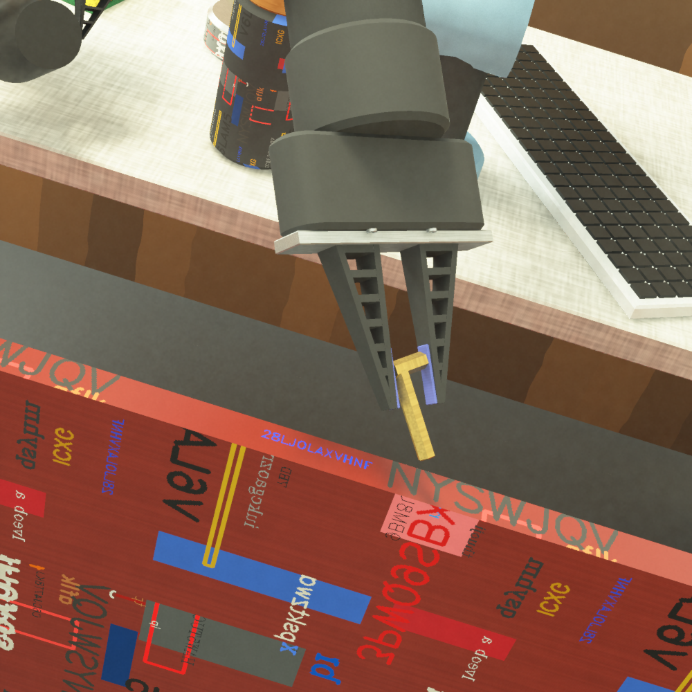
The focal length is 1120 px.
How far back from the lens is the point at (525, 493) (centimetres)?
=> approximately 164.9 centimeters
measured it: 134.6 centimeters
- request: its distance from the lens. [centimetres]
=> 134.6 centimeters
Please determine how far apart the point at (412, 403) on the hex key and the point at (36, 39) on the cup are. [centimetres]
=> approximately 35.5 centimeters
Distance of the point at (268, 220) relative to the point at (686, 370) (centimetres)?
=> approximately 28.6 centimeters
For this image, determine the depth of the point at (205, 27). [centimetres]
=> approximately 85.7 centimeters
